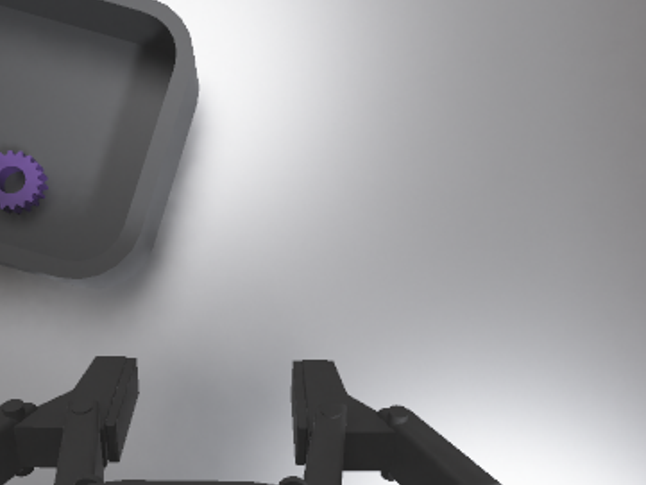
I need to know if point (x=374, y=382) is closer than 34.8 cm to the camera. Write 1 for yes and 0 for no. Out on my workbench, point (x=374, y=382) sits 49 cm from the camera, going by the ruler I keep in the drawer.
0
